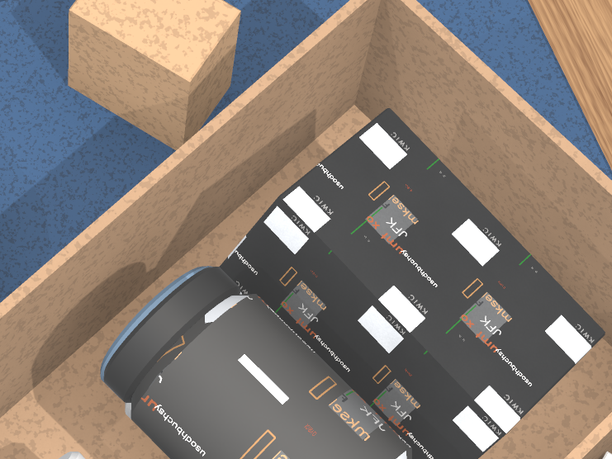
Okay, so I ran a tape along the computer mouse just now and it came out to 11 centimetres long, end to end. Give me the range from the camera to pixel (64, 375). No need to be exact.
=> 112 centimetres
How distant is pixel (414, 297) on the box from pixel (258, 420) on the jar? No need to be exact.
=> 8 centimetres
